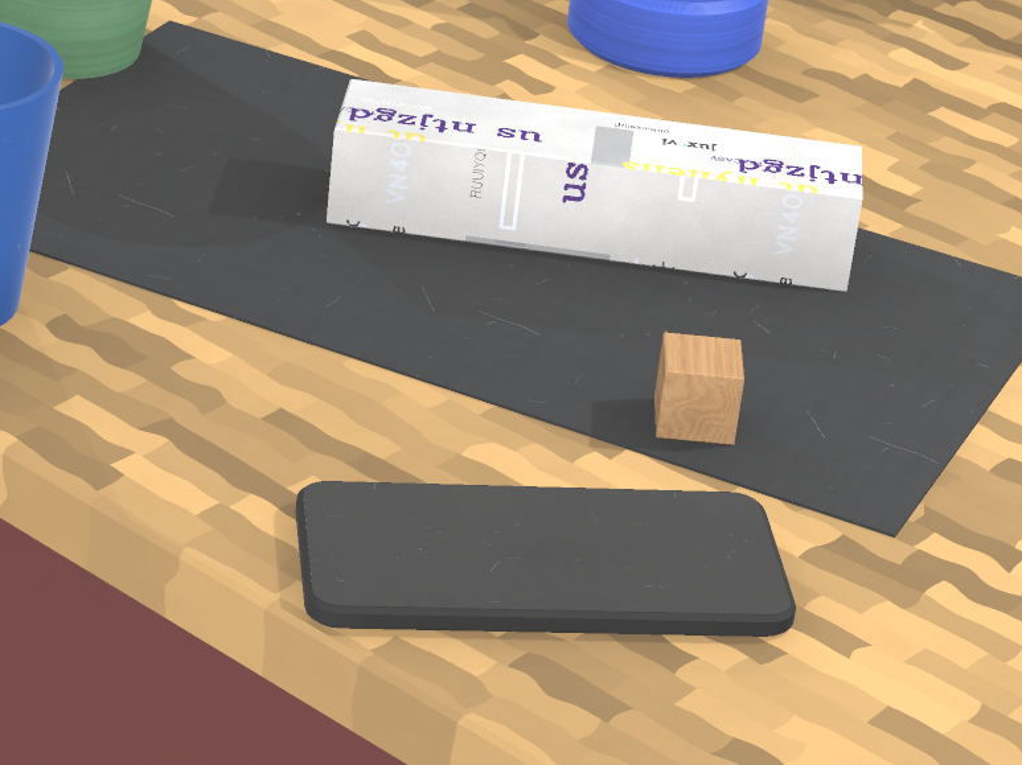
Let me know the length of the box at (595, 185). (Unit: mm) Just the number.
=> 197
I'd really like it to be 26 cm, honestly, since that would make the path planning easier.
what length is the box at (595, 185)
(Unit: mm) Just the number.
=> 197
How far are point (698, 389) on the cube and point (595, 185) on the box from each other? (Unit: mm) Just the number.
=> 132
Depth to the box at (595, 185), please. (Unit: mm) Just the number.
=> 1227
